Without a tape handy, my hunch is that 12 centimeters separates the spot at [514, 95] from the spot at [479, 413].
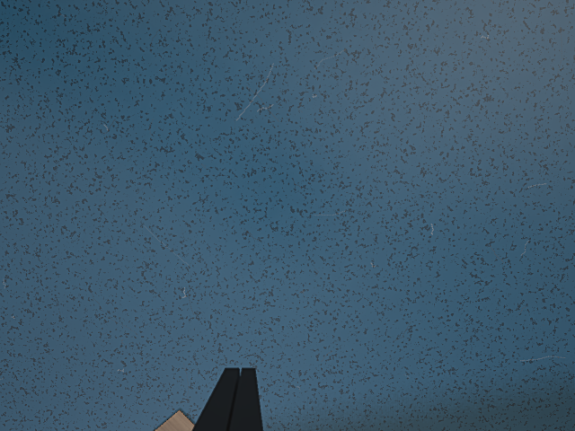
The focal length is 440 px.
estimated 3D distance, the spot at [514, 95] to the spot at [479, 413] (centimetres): 14
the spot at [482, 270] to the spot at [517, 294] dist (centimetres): 2
